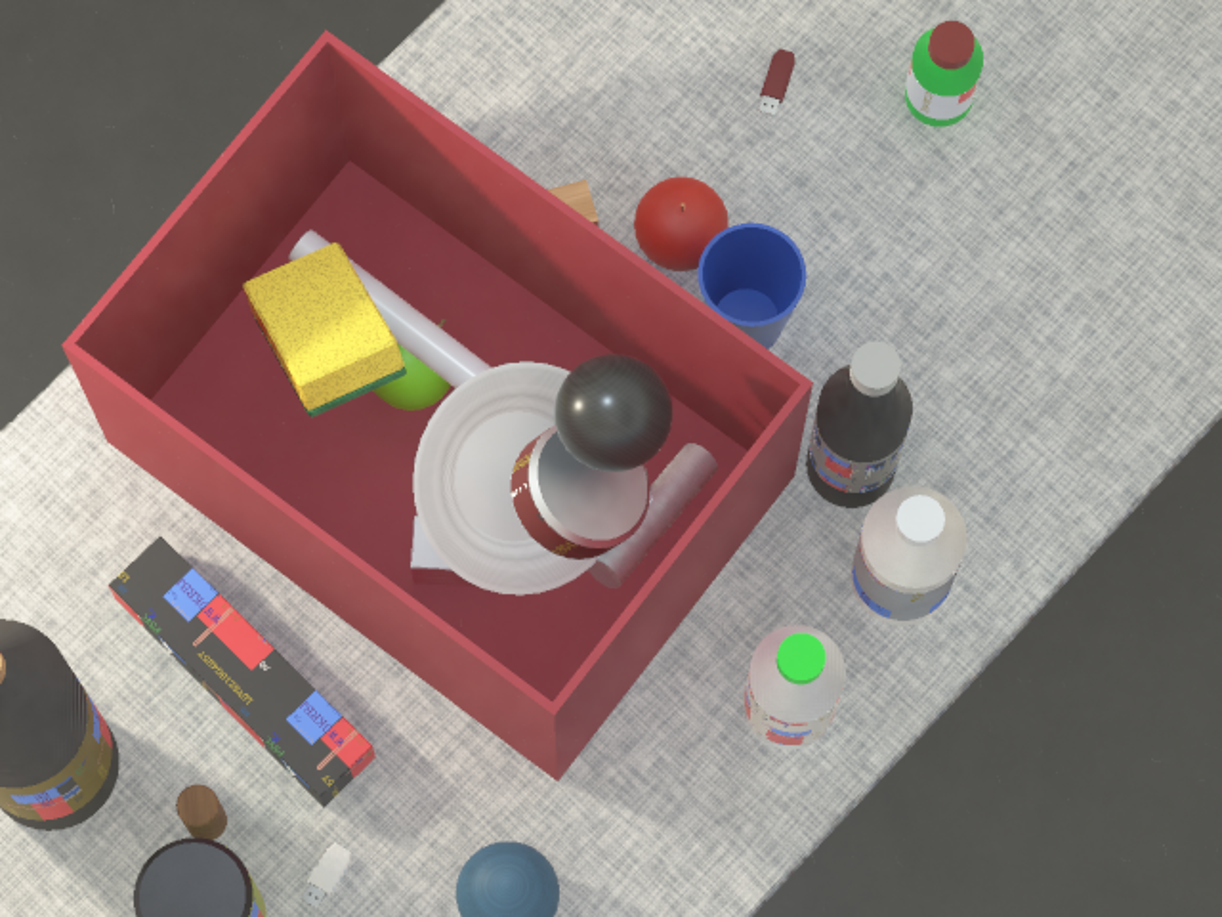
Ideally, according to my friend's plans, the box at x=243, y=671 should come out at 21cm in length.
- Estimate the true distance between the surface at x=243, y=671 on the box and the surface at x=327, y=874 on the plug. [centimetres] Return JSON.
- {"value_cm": 14}
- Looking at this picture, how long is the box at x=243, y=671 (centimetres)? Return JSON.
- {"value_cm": 20}
